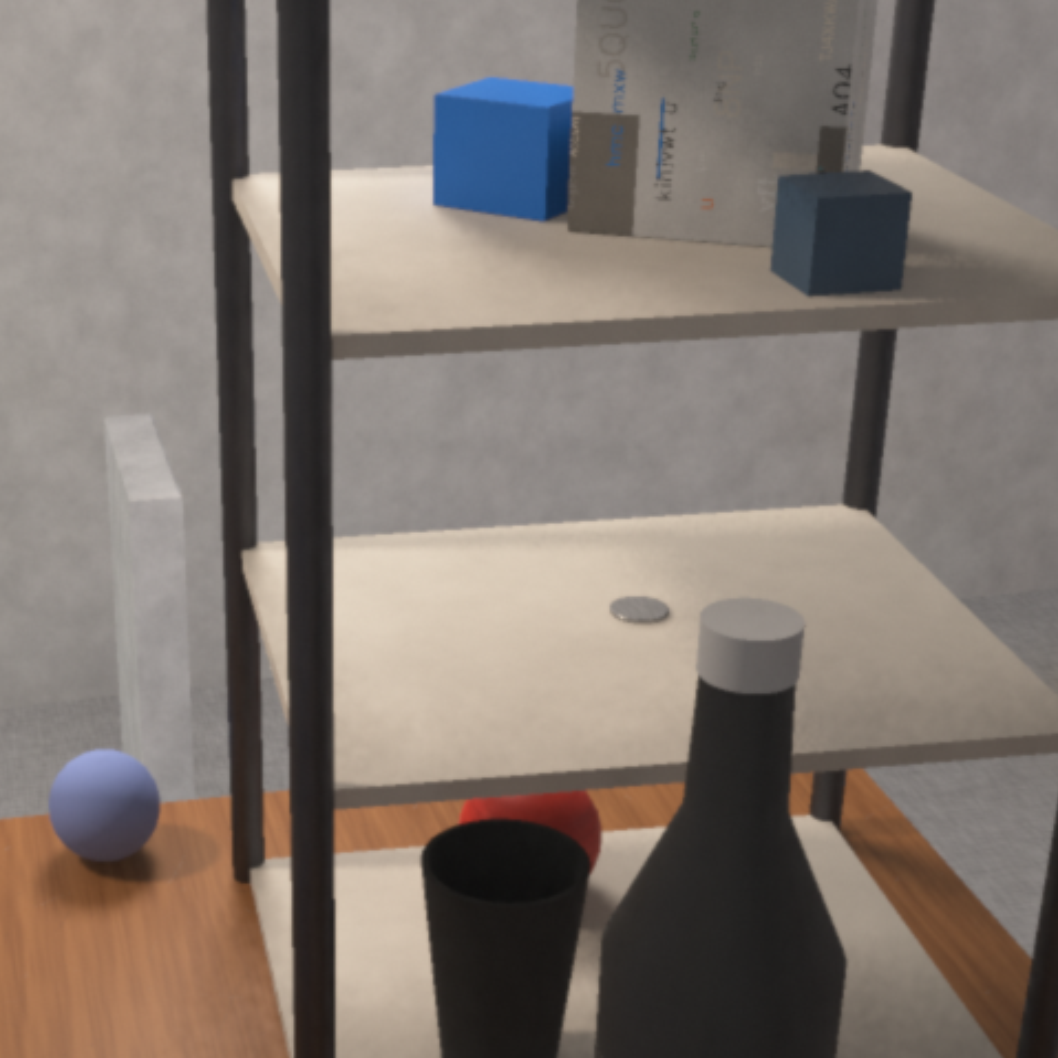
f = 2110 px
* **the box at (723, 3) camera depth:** 756 mm
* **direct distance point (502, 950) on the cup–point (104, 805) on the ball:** 272 mm
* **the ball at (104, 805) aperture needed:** 55 mm
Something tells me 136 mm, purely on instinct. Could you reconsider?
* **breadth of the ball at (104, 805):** 55 mm
